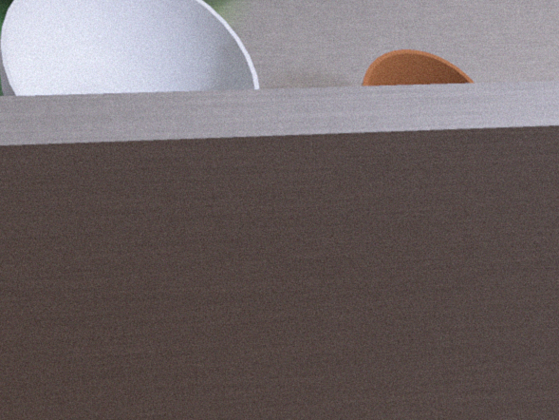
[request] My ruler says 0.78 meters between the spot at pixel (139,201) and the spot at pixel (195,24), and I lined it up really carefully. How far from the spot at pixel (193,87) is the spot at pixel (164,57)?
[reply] 0.026 meters
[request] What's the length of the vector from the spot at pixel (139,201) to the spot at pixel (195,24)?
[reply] 0.78 meters
